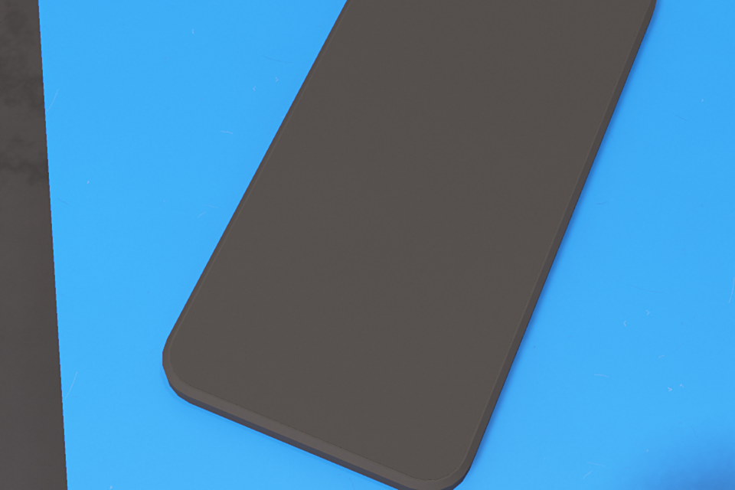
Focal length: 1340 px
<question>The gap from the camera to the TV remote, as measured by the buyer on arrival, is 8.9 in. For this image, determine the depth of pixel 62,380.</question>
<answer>Looks like 12.1 in.</answer>
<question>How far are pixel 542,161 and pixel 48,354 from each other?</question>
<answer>About 20.8 in, straight-line.</answer>
